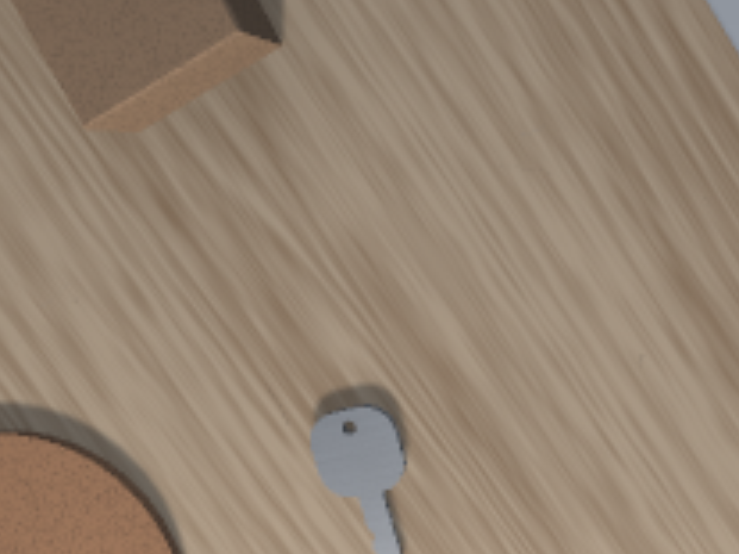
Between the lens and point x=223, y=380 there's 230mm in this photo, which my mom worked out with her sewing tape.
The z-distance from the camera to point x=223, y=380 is 230mm.
